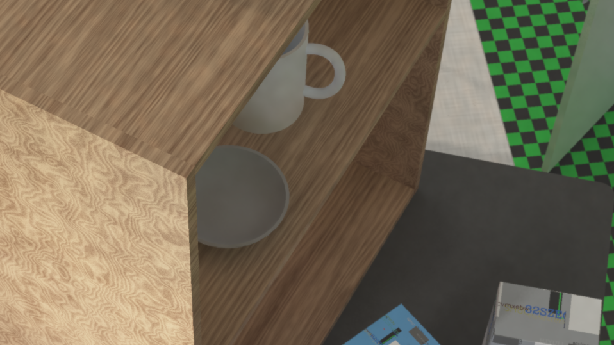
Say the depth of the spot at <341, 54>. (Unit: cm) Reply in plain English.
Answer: The spot at <341, 54> has a depth from the camera of 144 cm.
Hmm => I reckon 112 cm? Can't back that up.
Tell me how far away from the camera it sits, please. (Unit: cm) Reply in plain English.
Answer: Seen from the camera, the spot at <341, 54> lies at a depth of 144 cm.
